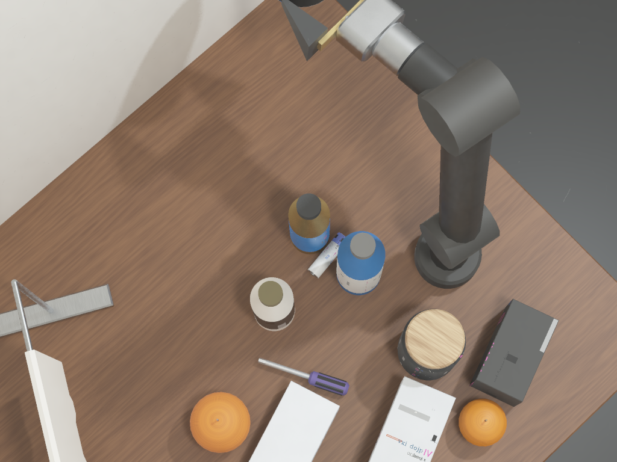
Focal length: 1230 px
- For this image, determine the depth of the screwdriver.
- 1.58m
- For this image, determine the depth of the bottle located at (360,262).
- 1.48m
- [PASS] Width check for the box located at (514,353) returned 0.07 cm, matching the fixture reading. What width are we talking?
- About 0.07m, going by the photo. Is 0.07 cm a typo?
